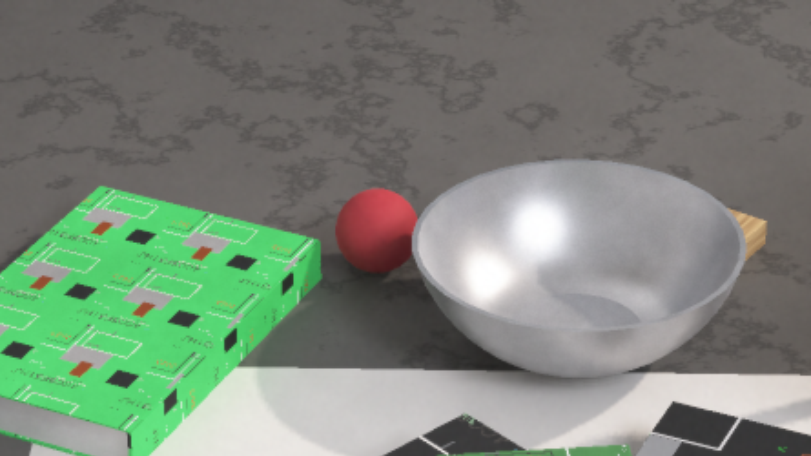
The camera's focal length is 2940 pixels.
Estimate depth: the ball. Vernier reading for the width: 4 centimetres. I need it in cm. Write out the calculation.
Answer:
Physical size: about 4.0 cm (from the question)
Endpoints: (336, 224), (411, 236)
Size in pixels = sqrt((411 - 336)^2 + (236 - 224)^2) = 76 px
Distance from the camera = focal length * physical size / size in pixels = 2940 * 4.0 / 76 = 154.7 cm
